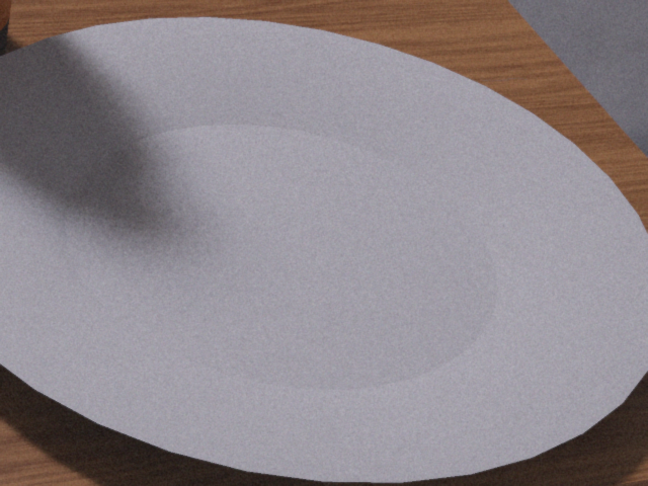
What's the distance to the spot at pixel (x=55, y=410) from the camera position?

About 55.9 centimeters

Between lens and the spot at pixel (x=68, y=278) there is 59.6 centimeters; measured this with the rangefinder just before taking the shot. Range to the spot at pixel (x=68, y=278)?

59.6 centimeters

